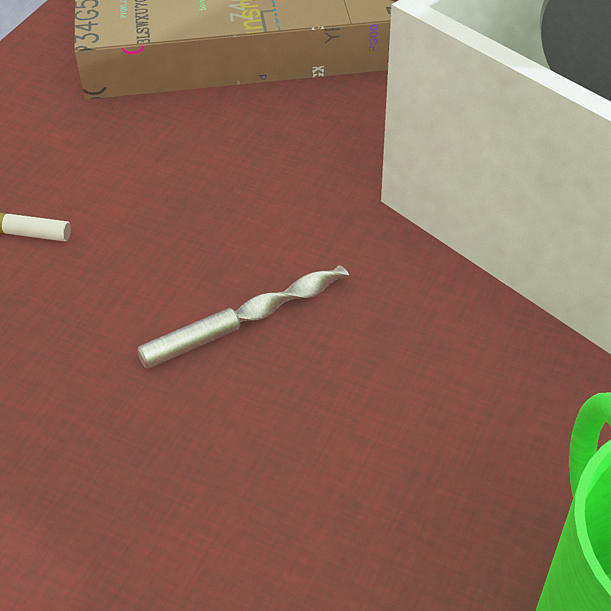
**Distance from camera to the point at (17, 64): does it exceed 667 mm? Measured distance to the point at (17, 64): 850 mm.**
Yes

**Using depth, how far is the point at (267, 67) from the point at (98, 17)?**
Approx. 138 mm

